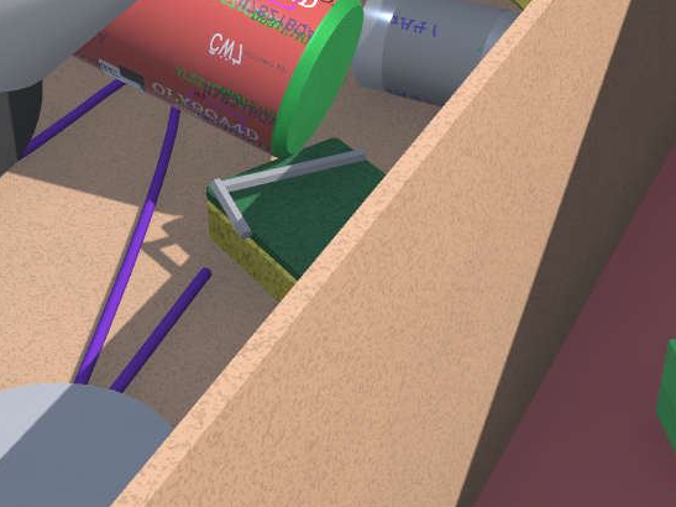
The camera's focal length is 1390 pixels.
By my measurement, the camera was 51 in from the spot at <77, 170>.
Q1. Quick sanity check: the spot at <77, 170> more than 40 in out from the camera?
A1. Yes.

